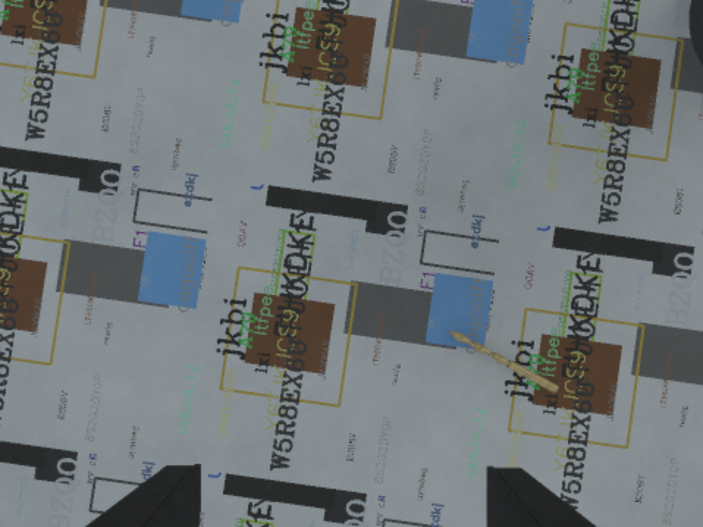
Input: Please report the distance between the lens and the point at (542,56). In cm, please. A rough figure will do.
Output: 27 centimeters
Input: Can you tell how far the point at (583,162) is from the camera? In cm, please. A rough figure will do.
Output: 27 centimeters
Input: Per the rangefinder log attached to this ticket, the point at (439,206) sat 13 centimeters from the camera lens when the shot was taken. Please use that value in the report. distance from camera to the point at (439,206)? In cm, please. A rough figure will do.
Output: 13 centimeters
